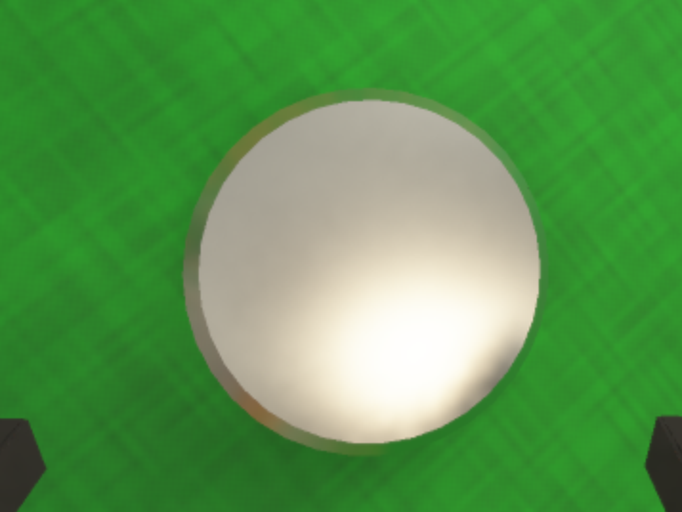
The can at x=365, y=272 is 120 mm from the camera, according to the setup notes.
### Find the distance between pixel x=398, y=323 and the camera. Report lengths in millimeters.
120 mm

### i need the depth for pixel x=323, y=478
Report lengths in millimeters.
152 mm

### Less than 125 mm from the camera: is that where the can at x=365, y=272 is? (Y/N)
Y

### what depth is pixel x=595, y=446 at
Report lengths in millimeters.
156 mm

